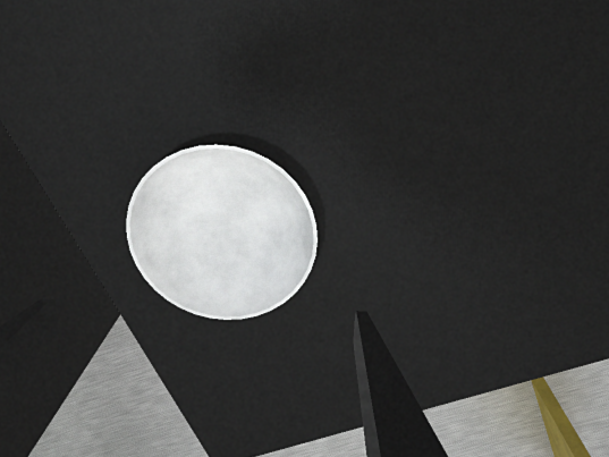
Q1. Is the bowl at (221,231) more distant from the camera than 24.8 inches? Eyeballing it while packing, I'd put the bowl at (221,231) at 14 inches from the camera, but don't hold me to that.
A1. No

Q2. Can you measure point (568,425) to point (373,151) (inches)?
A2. 51.8 inches

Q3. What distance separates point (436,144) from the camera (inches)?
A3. 17.2 inches

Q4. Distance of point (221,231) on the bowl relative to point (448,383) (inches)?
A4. 11.2 inches

